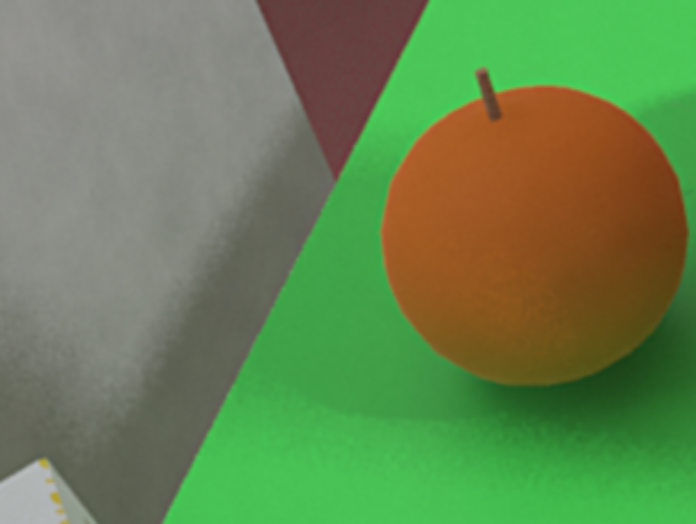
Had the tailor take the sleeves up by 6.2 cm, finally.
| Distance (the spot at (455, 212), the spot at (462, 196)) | 0.3 cm. |
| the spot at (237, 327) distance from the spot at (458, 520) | 52.1 cm. |
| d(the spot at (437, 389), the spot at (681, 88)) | 12.1 cm. |
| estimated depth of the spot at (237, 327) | 72.2 cm. |
